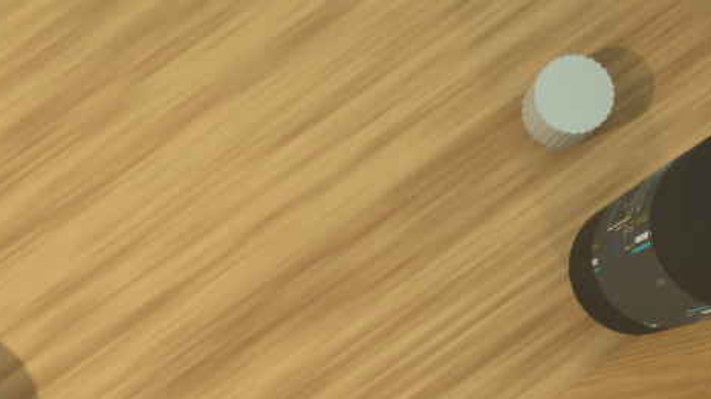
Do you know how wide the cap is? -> 1.5 inches
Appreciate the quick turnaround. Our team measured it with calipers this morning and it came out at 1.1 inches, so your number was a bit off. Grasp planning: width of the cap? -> 1.1 inches
